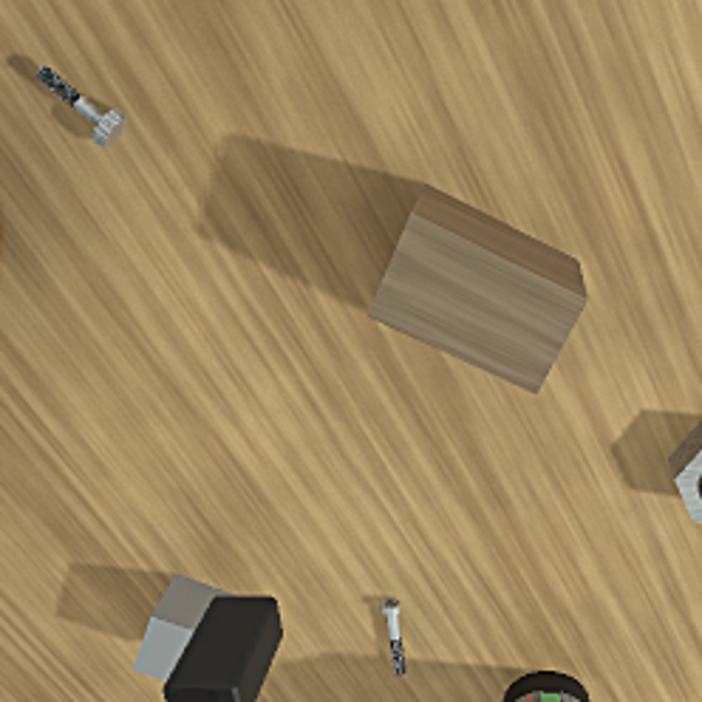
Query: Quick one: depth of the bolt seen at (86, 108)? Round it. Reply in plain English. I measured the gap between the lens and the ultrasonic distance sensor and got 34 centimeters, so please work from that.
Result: The camera depth at the bolt seen at (86, 108) is 35 centimeters.
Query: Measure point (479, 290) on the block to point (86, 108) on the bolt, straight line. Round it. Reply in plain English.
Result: The segment joining point (479, 290) on the block and point (86, 108) on the bolt has a length of 15 centimeters.
